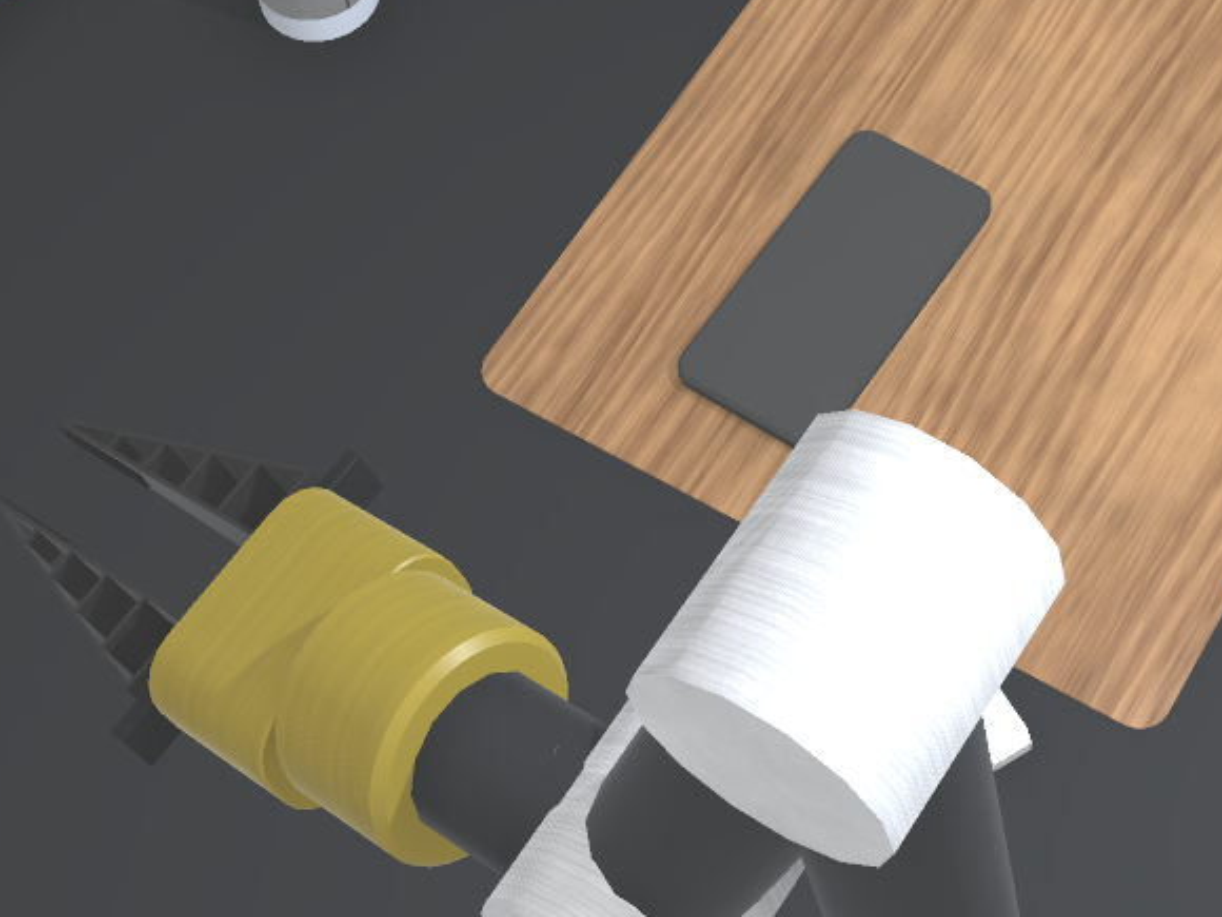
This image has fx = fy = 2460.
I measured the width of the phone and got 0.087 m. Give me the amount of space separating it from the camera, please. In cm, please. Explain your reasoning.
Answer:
Actual size ≈ 8.7 cm (from the question)
Endpoints: (770, 239), (901, 337)
Size in the image = √((901 − 770)² + (337 − 239)²) = 164 px
Depth = focal length × actual size ÷ size in the image = 2460 × 8.7 ÷ 164 = 130.5 cm
